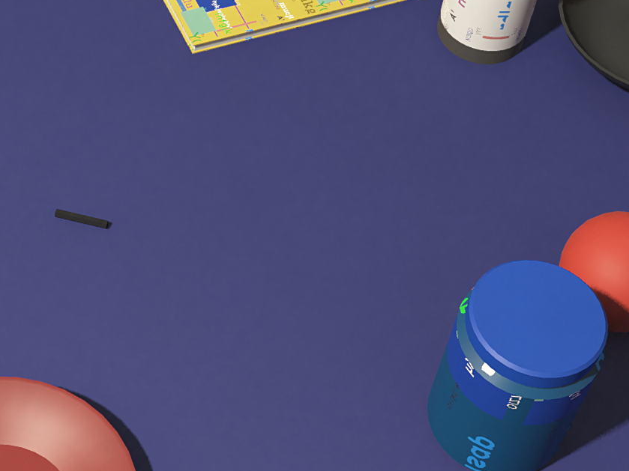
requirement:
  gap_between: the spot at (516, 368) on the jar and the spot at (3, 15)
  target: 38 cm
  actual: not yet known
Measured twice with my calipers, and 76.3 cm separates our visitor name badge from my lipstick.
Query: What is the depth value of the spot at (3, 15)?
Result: 107.4 cm
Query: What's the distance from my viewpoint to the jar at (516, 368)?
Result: 79.2 cm
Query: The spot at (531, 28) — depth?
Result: 113.2 cm
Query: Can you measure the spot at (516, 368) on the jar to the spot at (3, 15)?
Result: 50.9 cm
